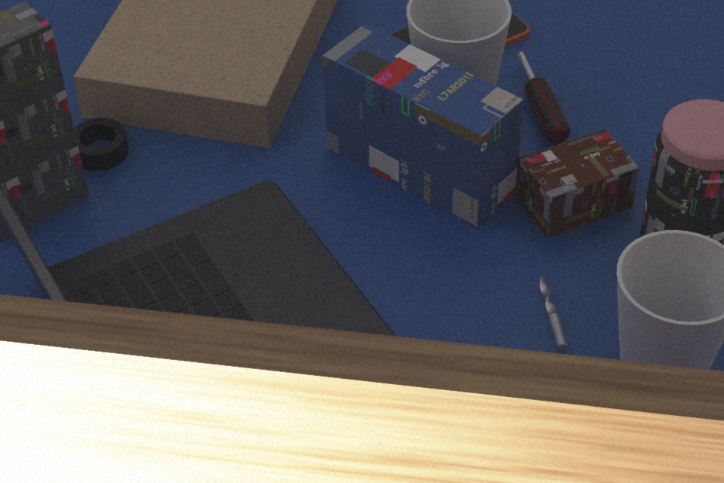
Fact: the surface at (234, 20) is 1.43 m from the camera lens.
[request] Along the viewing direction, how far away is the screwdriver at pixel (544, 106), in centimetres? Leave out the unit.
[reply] 137.4
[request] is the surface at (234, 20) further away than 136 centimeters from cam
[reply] yes
